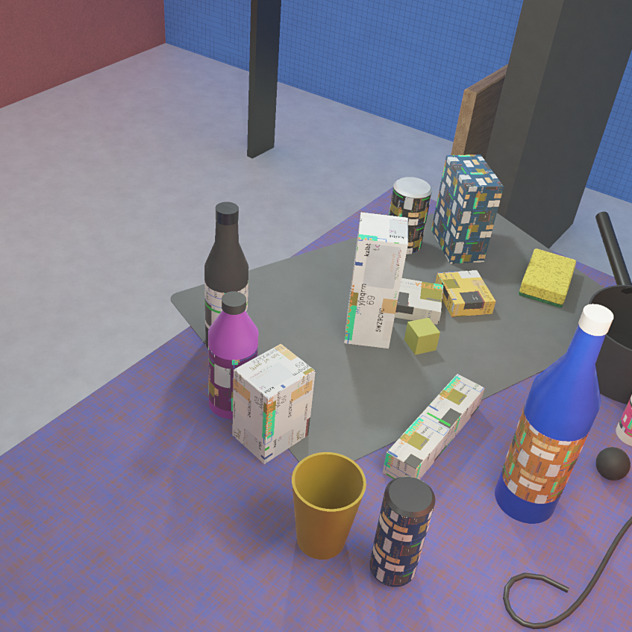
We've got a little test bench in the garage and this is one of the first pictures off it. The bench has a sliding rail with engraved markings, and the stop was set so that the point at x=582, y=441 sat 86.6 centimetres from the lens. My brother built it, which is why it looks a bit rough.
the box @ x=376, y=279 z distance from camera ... 110 centimetres
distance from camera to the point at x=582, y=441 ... 86.6 centimetres
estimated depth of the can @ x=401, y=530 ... 80 centimetres
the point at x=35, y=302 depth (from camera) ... 263.1 centimetres
